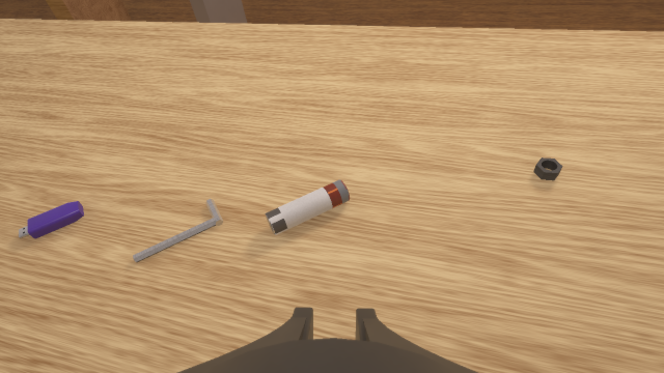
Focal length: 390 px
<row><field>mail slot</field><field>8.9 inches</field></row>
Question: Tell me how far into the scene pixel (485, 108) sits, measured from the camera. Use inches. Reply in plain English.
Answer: The scene depth at pixel (485, 108) is 11.5 inches.

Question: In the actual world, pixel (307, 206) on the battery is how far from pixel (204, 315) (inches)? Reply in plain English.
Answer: The distance from pixel (307, 206) on the battery to pixel (204, 315) is 3.1 inches.

